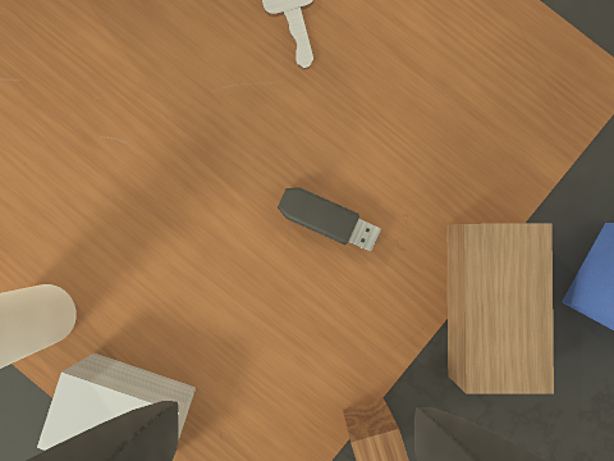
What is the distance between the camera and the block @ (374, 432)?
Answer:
170 mm
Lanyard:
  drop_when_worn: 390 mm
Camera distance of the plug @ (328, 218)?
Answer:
189 mm
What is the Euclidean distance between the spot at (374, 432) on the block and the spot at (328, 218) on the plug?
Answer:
93 mm
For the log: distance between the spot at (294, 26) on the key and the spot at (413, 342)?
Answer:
163 mm
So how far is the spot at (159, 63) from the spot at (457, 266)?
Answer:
172 mm
